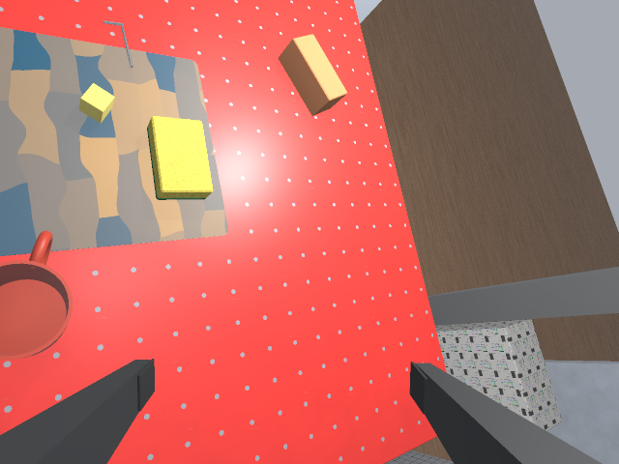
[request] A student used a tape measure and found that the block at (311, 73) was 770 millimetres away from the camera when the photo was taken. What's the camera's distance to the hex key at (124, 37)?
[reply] Roughly 615 millimetres
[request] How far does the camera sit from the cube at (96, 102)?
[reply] Roughly 530 millimetres
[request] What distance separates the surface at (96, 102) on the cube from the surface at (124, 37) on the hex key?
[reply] Roughly 165 millimetres
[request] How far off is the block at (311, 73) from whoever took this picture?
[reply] 770 millimetres
